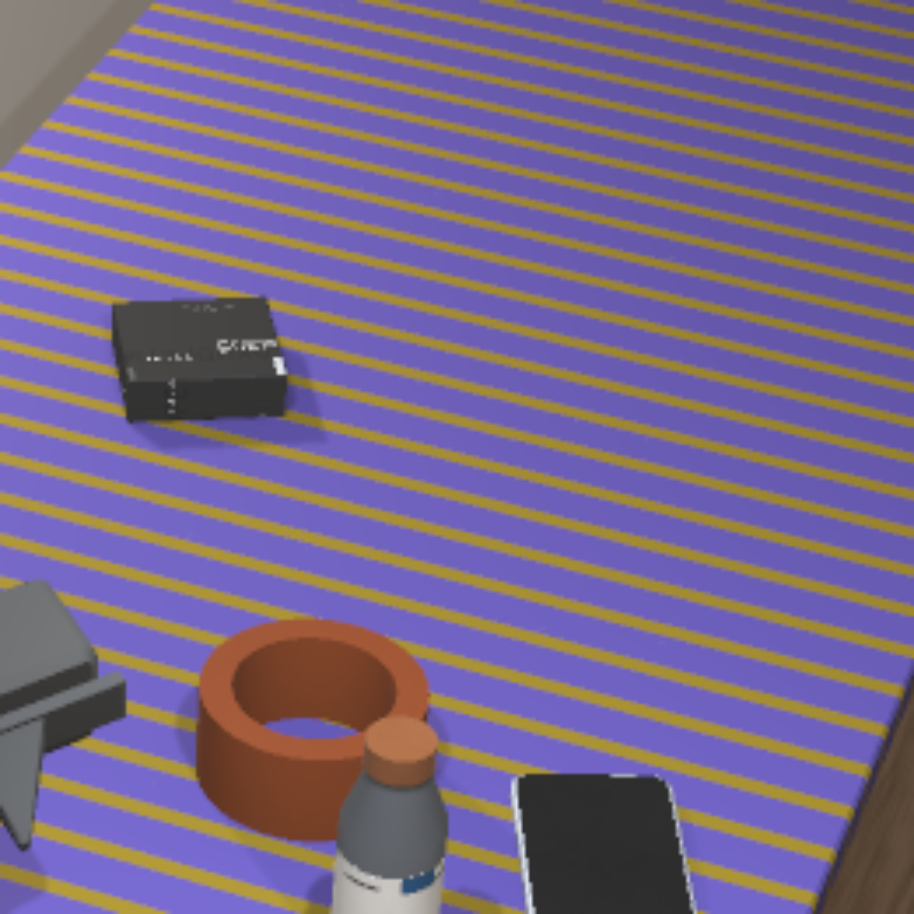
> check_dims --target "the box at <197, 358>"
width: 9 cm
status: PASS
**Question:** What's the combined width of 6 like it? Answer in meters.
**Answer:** 0.54

